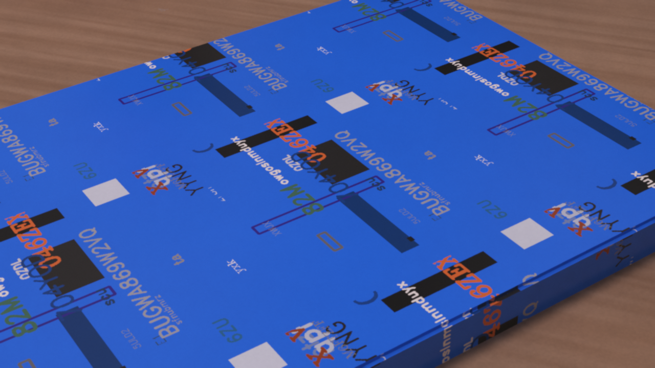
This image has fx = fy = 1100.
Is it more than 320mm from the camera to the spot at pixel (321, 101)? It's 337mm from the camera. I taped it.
yes
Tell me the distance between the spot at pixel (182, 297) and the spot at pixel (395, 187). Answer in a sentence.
The vector from the spot at pixel (182, 297) to the spot at pixel (395, 187) has a length of 69mm.
